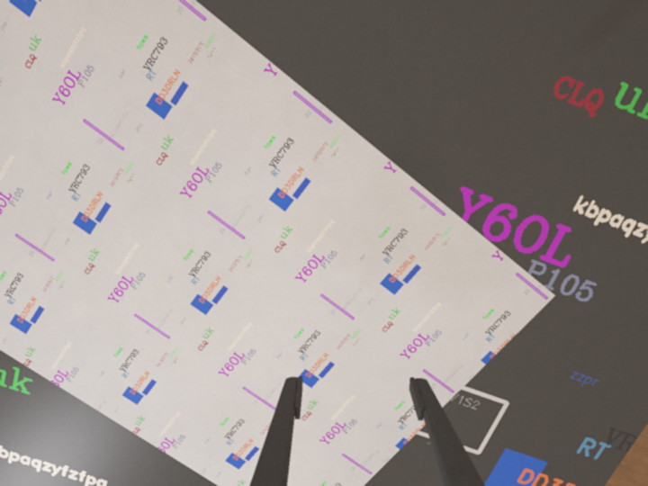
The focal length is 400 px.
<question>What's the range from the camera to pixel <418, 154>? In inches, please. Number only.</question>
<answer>7.5</answer>
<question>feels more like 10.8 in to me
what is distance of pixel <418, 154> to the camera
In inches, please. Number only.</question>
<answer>7.5</answer>
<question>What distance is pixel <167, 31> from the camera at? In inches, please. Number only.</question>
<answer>7</answer>
